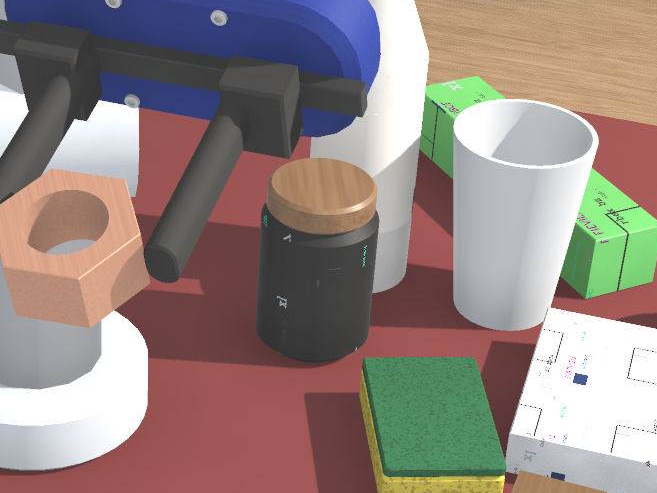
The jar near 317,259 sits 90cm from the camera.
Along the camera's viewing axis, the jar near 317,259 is 90cm out.
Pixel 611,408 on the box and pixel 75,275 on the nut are 46.8cm apart.
